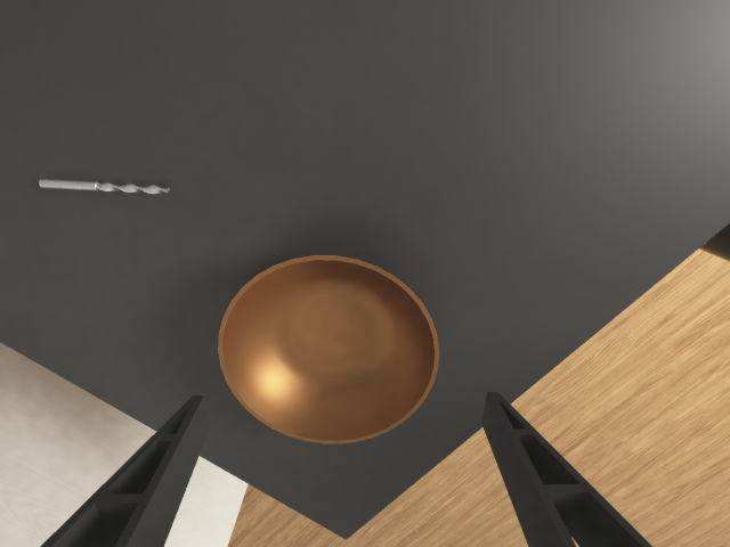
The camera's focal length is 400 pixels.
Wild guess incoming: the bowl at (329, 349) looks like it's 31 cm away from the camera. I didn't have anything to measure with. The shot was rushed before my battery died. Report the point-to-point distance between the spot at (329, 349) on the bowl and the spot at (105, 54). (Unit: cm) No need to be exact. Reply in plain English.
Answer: roughly 23 cm
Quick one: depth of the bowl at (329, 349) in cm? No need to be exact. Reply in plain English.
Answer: 30 cm from the camera.
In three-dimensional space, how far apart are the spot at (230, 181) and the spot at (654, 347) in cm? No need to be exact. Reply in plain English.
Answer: Close to 144 cm.
